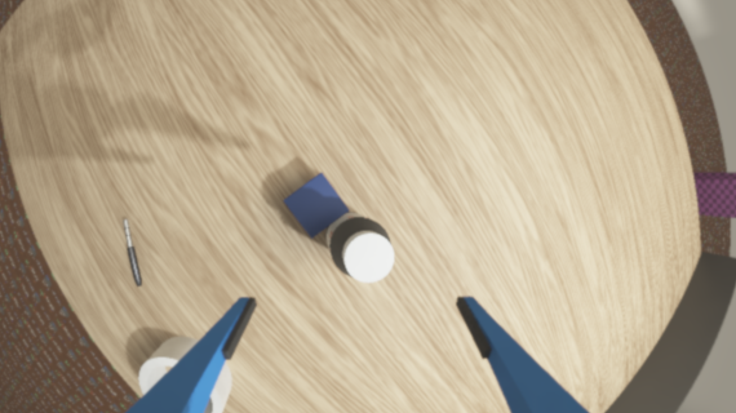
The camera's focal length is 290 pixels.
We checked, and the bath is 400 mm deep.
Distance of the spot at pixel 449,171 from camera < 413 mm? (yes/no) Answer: yes
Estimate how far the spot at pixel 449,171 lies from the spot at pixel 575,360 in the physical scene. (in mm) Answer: 391
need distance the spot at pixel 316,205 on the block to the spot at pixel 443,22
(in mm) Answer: 253
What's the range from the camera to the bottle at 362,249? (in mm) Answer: 173
